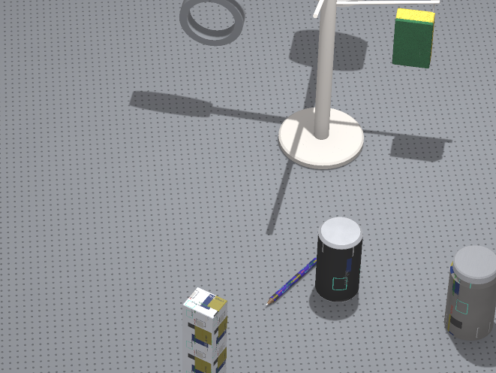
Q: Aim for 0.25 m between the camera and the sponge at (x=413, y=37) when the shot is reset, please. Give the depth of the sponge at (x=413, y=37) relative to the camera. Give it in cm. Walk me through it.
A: True span ≈ 5.8 cm
Endpoints: (394, 36), (432, 40)
Span in pixels = √((432 − 394)² + (40 − 36)²) = 38 px
Focal length ≈ 2260 px
Depth = focal length × true span / span in pixels = 2260 × 5.8 / 38 = 344.9 cm
